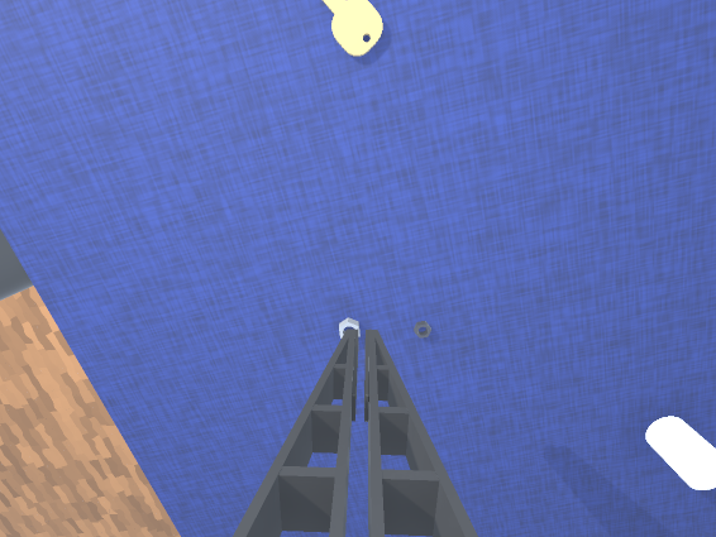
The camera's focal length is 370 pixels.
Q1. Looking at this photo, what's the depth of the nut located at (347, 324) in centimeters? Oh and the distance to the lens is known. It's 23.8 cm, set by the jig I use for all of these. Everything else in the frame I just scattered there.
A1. 23.8

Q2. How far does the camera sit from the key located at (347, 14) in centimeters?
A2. 18.4

